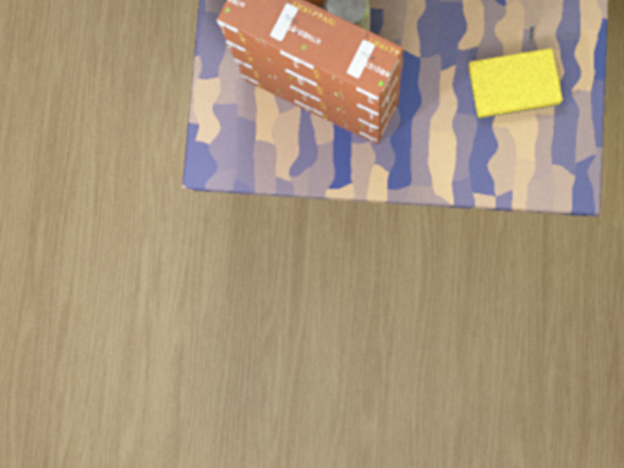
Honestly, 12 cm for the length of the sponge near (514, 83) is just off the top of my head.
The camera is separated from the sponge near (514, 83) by 173 cm.
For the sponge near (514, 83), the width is 7 cm.
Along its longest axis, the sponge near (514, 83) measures 10 cm.
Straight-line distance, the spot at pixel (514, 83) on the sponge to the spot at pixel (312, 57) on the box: 37 cm.
